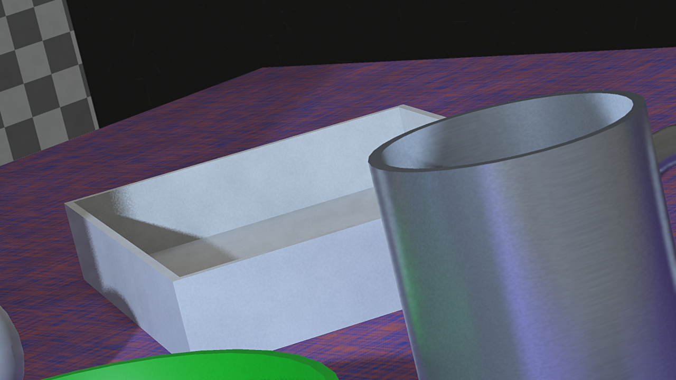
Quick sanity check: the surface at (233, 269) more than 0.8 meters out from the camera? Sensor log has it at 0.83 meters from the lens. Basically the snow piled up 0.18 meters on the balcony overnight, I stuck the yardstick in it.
yes
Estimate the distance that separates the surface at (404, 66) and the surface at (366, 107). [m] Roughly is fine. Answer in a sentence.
The distance from the surface at (404, 66) to the surface at (366, 107) is 0.11 meters.
